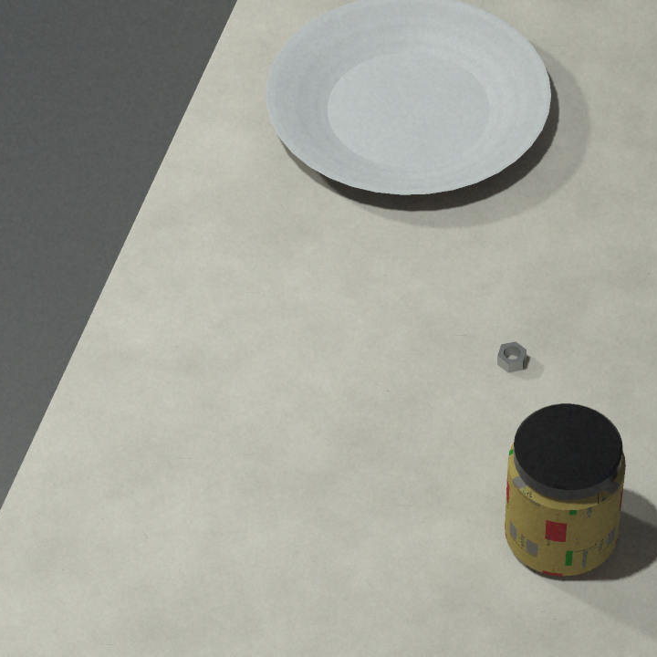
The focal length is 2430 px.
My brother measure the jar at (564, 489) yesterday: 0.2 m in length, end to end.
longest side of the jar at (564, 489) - 0.2 m
